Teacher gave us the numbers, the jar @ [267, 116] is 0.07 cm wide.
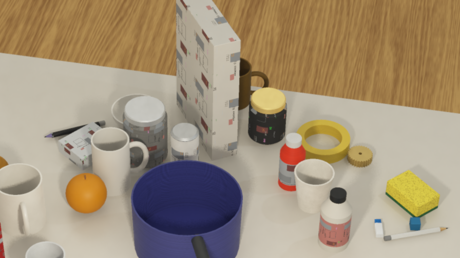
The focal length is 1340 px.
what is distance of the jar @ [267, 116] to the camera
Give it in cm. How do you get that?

0.07 cm can't be right, so I'll go by the picture.
True span ≈ 7.4 cm
Edge pixels: (248, 115), (286, 117)
Span in pixels = √((286 - 248)² + (117 - 115)²) = 38 px
Distance from the camera = focal length × true span / span in pixels = 1340 × 7.4 / 38 = 260.9 cm
